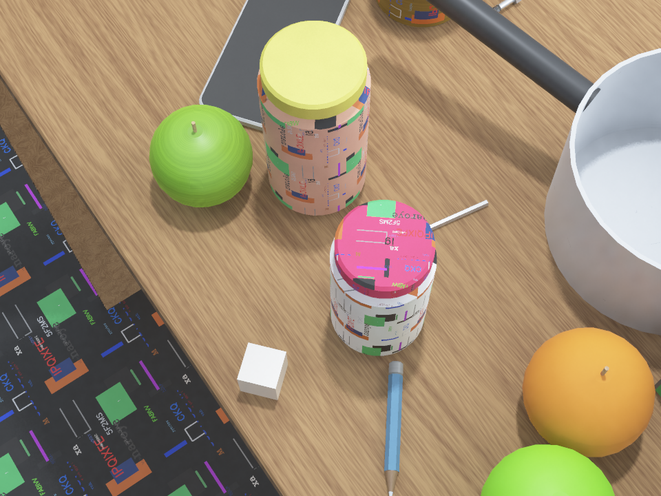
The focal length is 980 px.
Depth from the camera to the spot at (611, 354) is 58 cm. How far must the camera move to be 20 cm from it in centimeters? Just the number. 38
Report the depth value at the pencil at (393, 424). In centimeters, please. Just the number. 62.6
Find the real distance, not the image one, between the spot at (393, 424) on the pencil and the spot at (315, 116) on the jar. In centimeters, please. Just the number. 20.2
